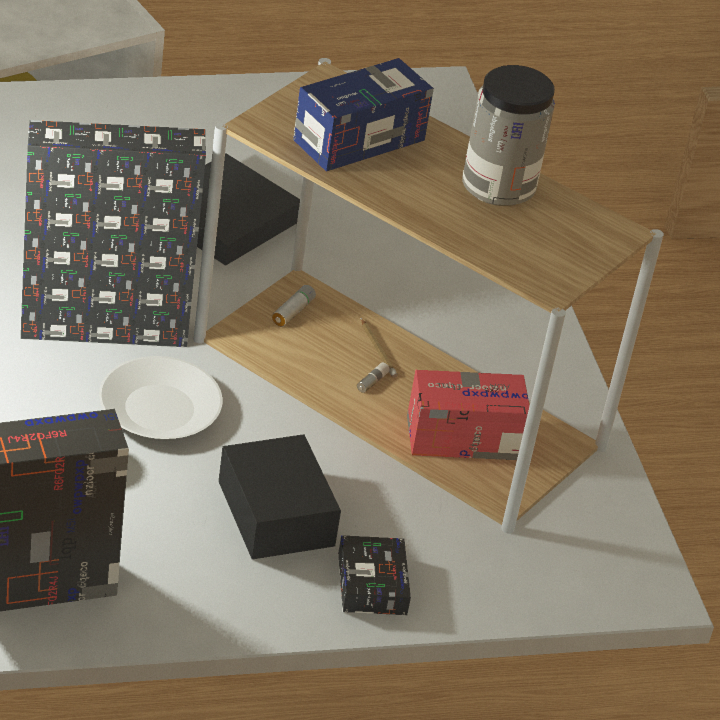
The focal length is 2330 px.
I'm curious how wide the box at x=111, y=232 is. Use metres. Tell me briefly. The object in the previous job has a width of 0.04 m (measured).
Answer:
Maybe 0.2 m.
